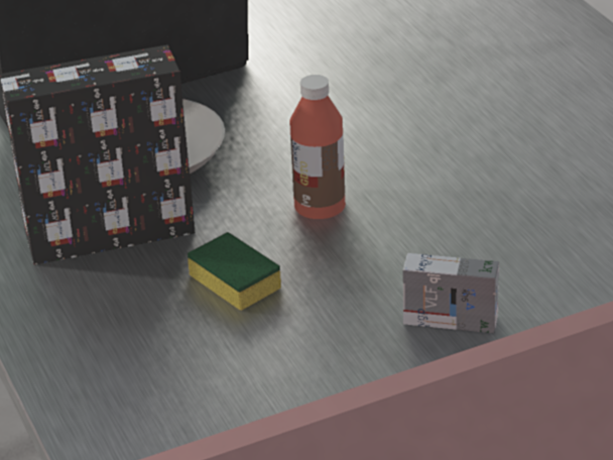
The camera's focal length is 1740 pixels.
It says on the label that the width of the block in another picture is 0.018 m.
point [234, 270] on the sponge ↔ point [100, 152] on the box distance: 0.2 m
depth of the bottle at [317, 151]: 1.8 m
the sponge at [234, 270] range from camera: 1.8 m
